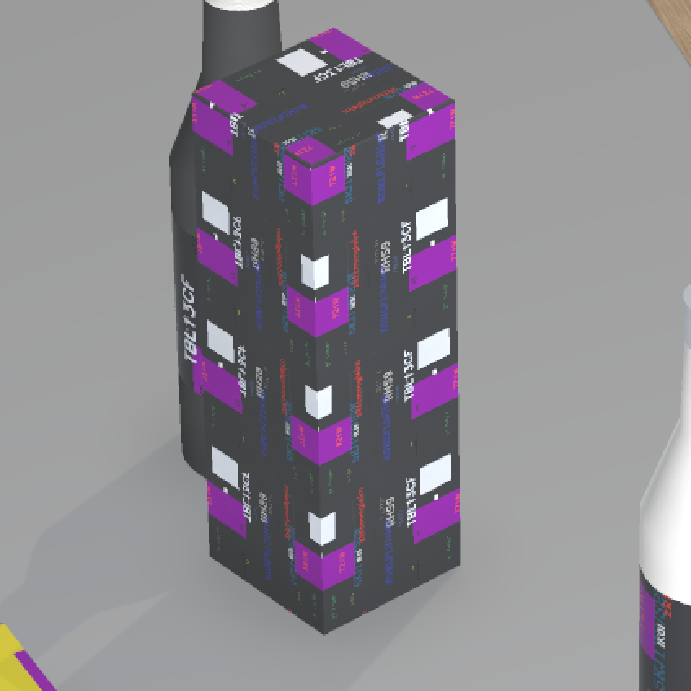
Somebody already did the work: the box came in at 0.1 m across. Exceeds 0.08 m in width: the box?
yes

